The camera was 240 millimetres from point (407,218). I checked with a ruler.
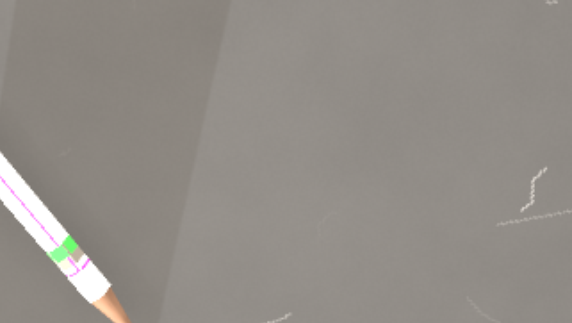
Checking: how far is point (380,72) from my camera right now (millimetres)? 225
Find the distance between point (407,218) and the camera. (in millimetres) 240
